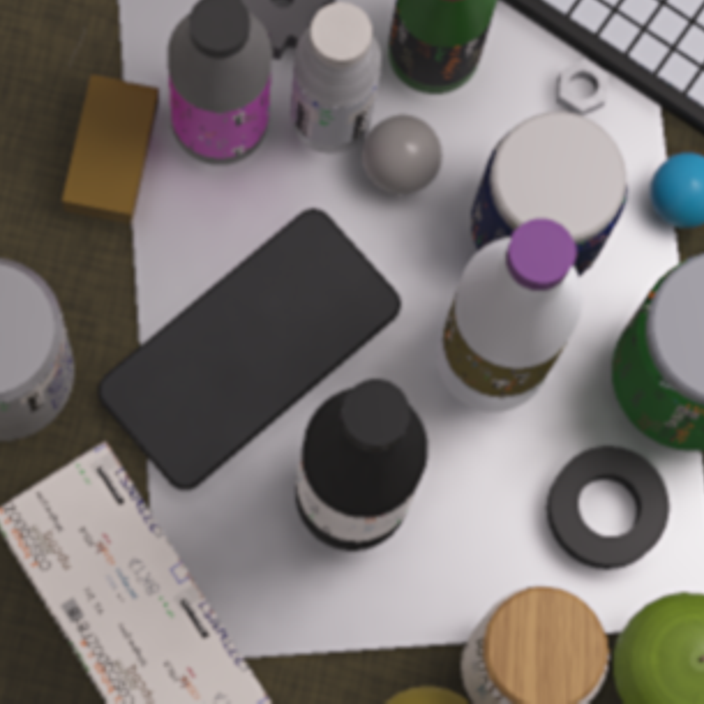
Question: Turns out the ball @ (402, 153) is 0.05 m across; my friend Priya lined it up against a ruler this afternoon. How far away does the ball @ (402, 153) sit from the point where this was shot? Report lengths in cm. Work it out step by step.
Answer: Real size = 5.0 cm (from the question)
Edges: (363, 154), (442, 154)
Apparent size = 442 - 363 = 79 px
Focal length ≈ 2700 px
Depth = focal length · real size / apparent size = 2700 · 5.0 / 79 = 170.9 cm
